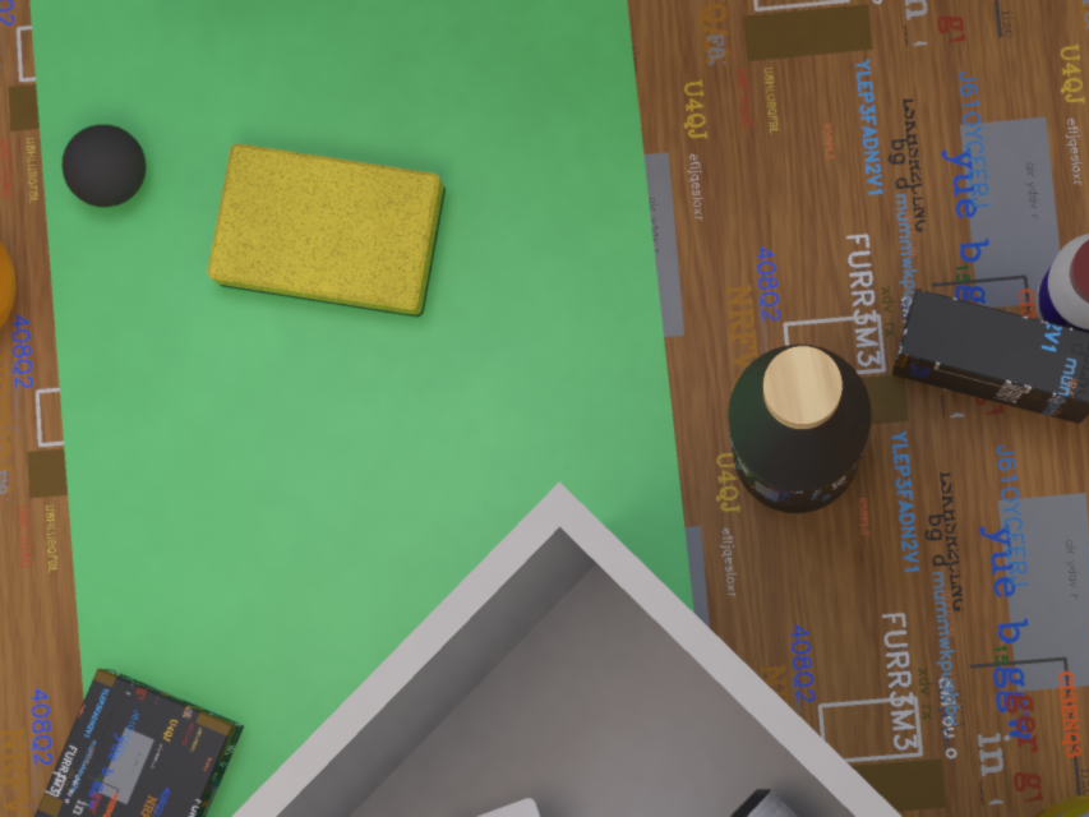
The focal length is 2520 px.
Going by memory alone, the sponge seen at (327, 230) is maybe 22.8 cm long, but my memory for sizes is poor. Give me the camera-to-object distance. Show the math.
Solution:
True size ≈ 10.4 cm
Opposite edges: (219, 212), (434, 246)
Size in the image = √((434 - 219)² + (246 - 212)²) = 218 px
Depth = focal length × true size / size in the image = 2520 × 10.4 / 218 = 120.2 cm
